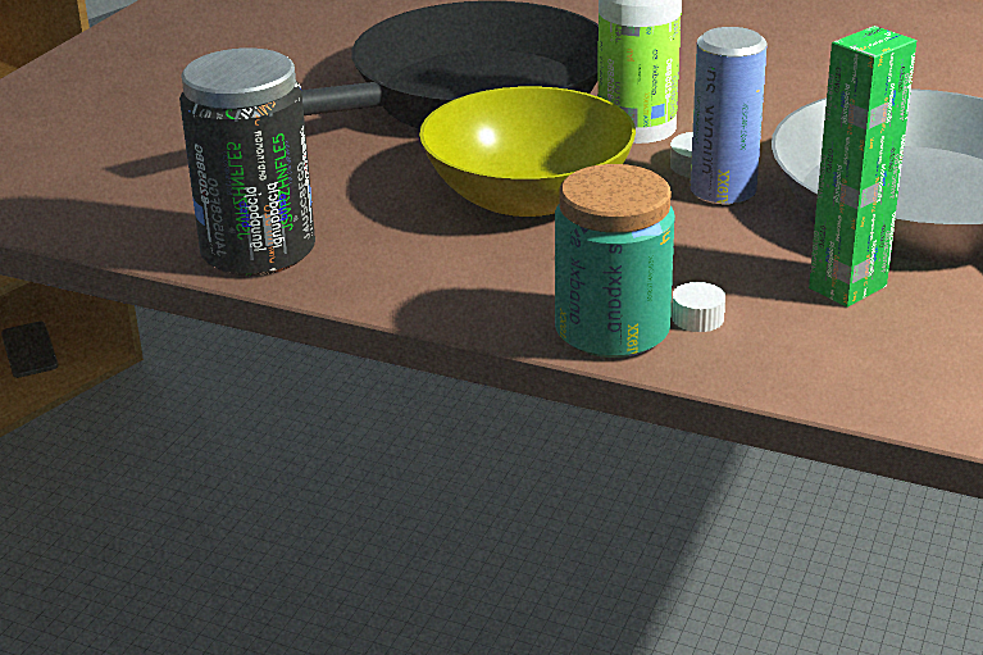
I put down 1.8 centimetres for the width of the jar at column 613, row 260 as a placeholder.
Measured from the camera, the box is 102.8 centimetres away.
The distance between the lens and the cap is 105.3 centimetres.
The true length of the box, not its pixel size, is 19.7 centimetres.
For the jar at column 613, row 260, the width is 7.6 centimetres.
